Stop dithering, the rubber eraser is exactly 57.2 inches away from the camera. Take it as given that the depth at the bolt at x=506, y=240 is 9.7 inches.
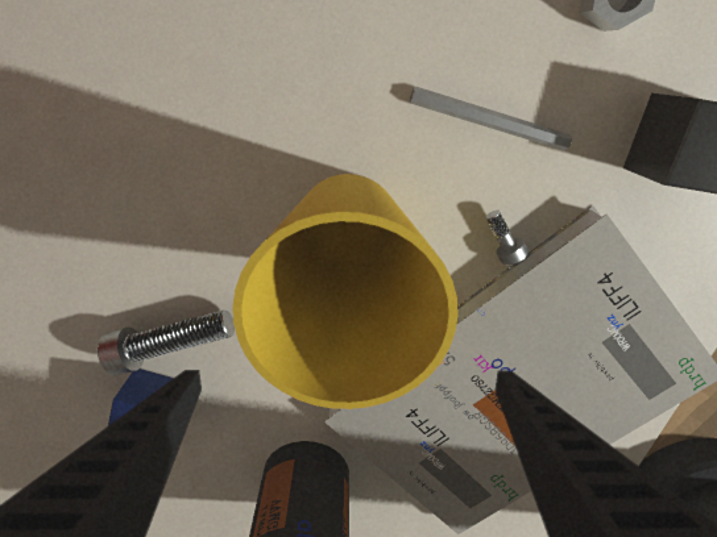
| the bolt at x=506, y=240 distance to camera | 9.7 inches |
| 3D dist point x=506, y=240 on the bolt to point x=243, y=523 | 10.6 inches |
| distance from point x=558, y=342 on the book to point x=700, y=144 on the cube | 4.7 inches |
